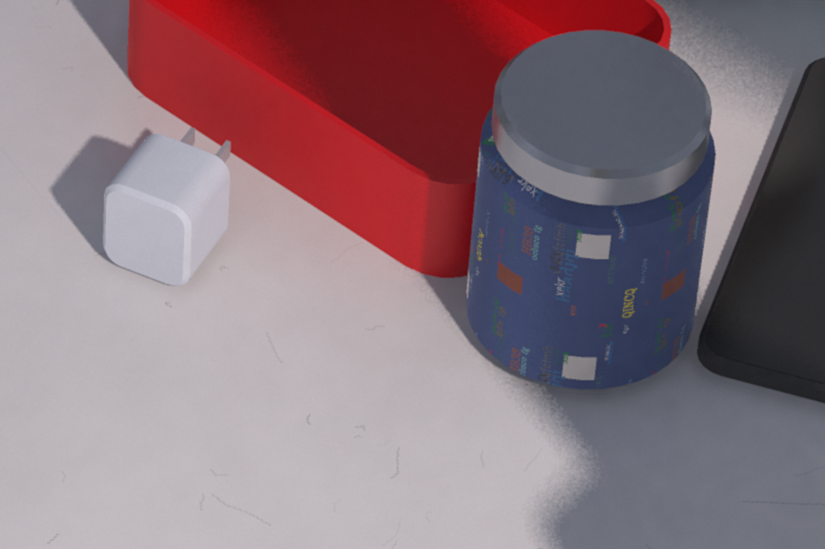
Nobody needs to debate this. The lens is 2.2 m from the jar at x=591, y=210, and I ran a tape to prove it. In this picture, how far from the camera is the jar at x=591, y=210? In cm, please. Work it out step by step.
Distance ≈ 220.0 cm, as given
So the depth is 220.0 cm.
